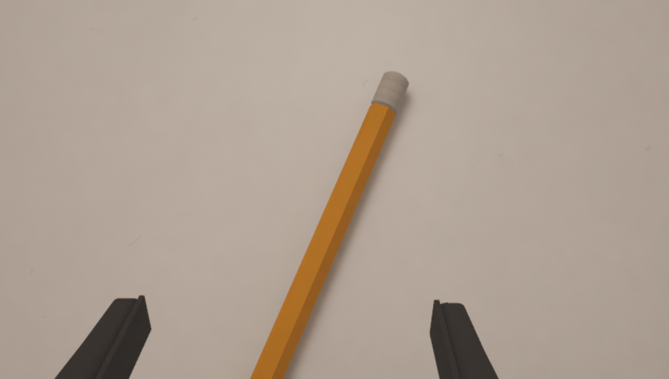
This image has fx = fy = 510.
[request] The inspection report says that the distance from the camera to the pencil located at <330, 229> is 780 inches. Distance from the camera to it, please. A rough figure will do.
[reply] I think there's been a mix-up: it looks like 7 inches, not 780 inches.
